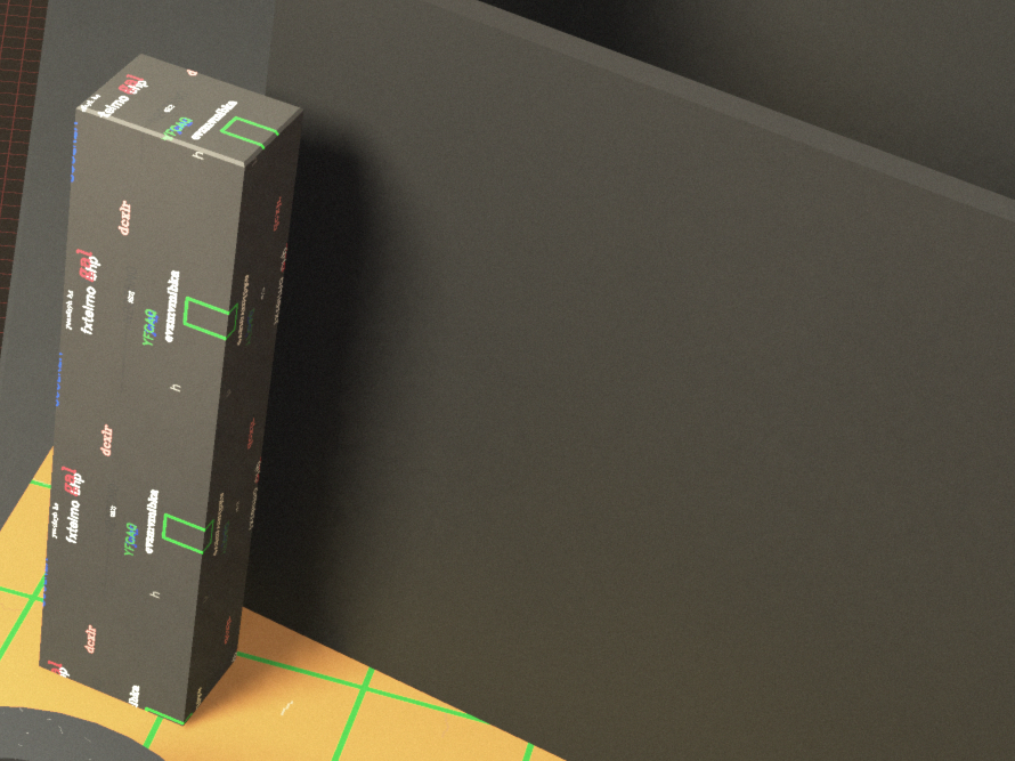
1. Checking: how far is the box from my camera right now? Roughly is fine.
0.71 m
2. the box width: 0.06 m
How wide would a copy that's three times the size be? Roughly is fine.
0.18 m
